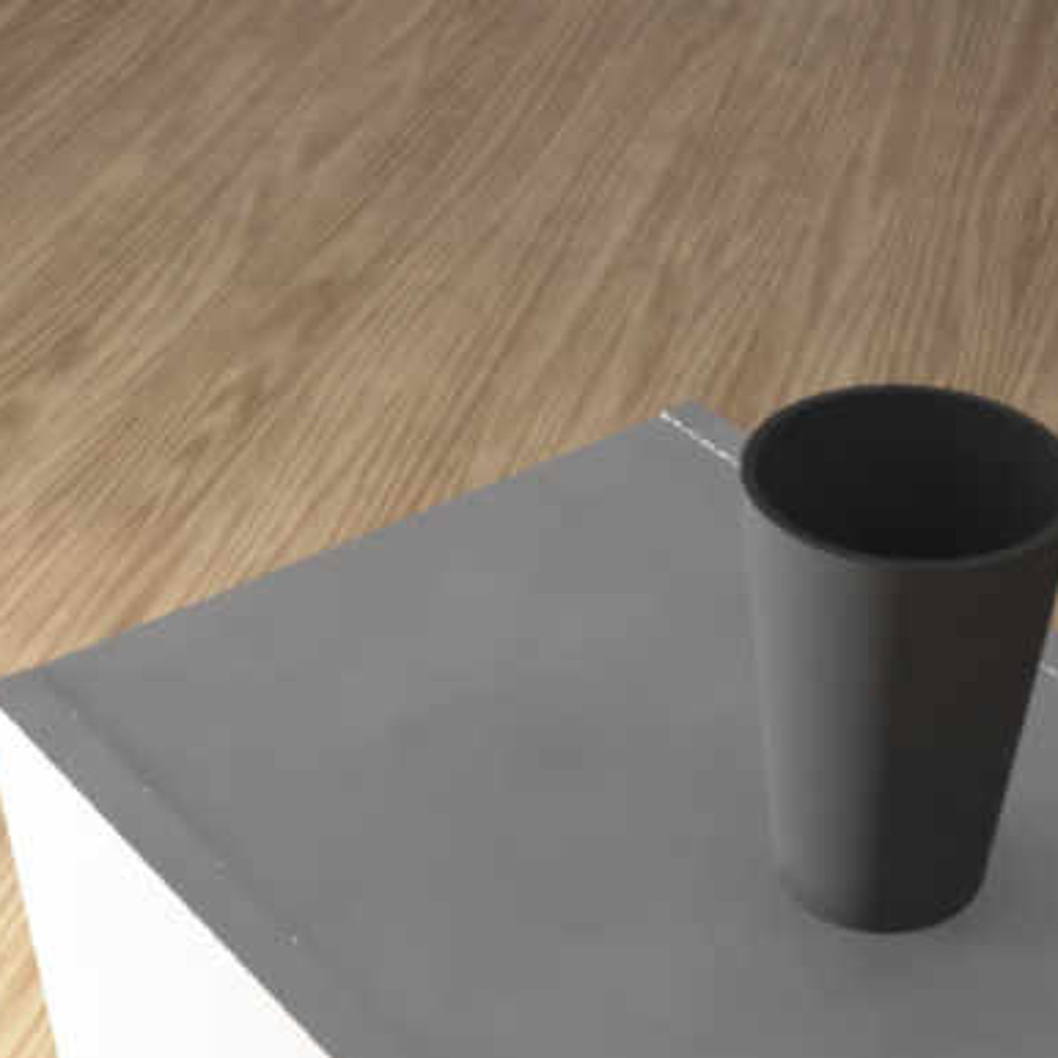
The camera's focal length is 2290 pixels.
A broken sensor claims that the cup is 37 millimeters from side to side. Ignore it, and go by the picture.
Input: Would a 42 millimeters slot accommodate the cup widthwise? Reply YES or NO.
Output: NO.
